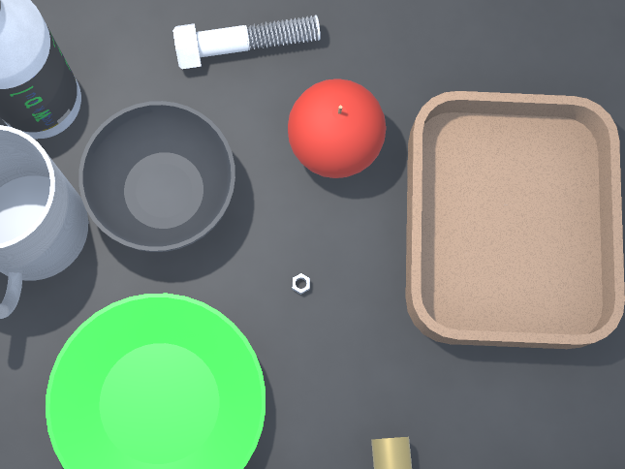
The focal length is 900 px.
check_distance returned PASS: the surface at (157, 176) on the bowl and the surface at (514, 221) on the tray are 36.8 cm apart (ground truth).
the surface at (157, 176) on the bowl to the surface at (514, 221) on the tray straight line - 36.8 cm
